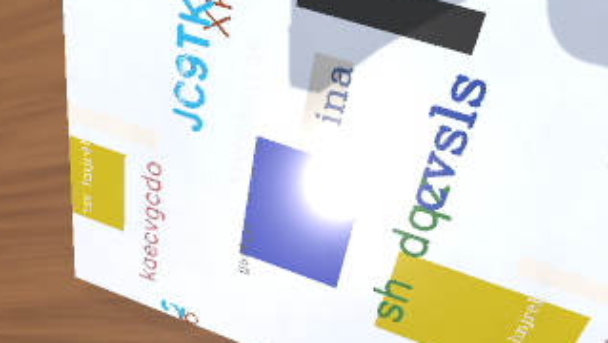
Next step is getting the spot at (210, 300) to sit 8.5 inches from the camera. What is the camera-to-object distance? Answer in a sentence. In camera coordinates, the spot at (210, 300) has a depth of 8.7 inches.
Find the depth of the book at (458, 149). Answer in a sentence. The book at (458, 149) sits 6.4 inches from the camera.
